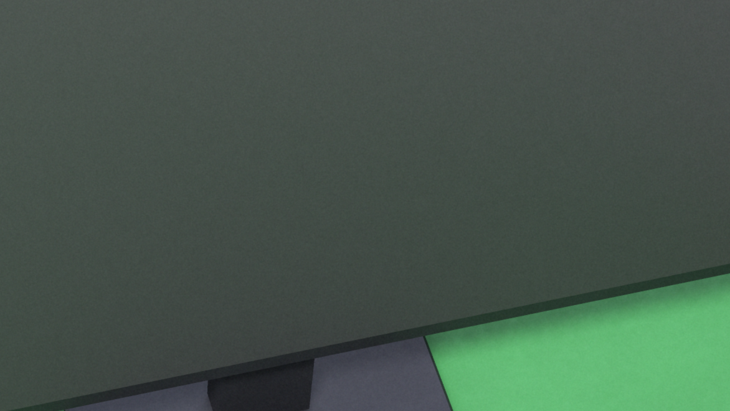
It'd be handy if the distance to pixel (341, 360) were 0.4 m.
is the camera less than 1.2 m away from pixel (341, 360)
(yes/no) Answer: No
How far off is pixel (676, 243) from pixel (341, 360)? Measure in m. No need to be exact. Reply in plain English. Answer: Between pixel (341, 360) and pixel (676, 243), the distance is 0.2 m.
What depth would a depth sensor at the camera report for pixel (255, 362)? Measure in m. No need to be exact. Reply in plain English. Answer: The depth of pixel (255, 362) is 1.4 m.
